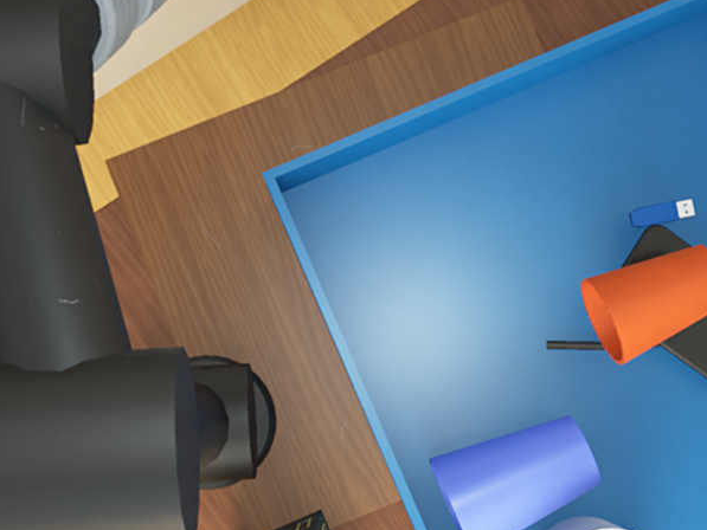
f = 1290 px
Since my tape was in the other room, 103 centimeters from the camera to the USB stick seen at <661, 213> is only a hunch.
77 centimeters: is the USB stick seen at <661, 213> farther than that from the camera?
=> Yes
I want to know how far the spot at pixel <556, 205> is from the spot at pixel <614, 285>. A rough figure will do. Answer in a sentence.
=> The spot at pixel <556, 205> and the spot at pixel <614, 285> are 12 centimeters apart.
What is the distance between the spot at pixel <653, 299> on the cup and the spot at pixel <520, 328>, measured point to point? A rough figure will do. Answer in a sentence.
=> In the real scene, the spot at pixel <653, 299> on the cup and the spot at pixel <520, 328> are separated by 13 centimeters, point to point.
